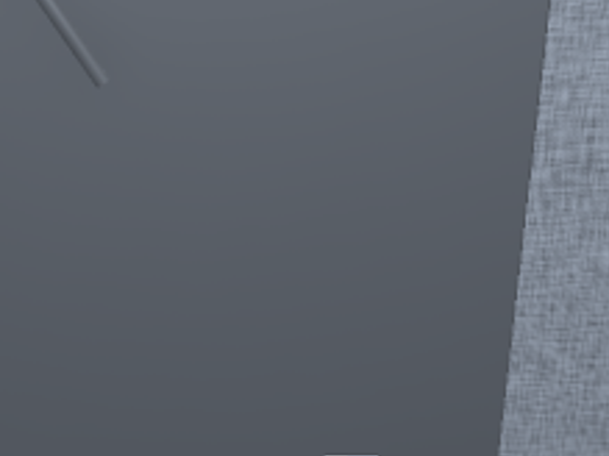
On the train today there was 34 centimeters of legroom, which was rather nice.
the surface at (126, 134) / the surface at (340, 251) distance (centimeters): 10
